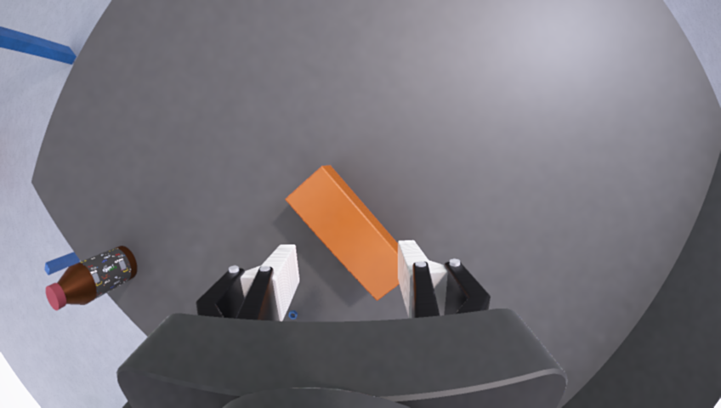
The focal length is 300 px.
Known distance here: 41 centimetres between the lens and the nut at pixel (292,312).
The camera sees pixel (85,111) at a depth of 38 centimetres.
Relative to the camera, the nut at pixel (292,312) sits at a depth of 41 centimetres.
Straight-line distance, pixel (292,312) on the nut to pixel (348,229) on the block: 18 centimetres.
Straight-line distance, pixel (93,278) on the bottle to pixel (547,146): 70 centimetres.
